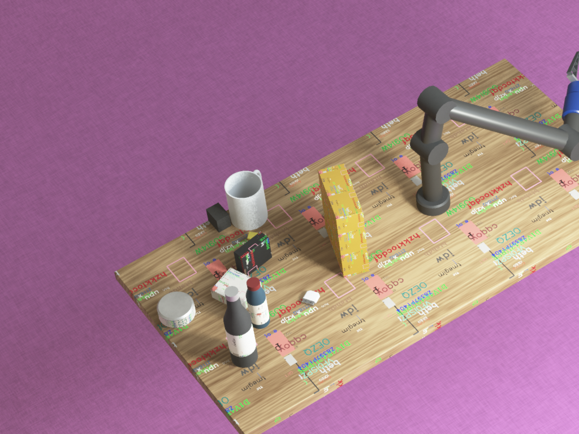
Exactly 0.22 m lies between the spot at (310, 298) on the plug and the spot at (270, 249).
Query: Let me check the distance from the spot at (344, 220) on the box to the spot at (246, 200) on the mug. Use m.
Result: 0.39 m
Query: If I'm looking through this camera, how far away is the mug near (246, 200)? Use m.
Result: 6 m
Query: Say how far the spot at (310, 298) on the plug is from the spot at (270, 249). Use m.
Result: 0.22 m
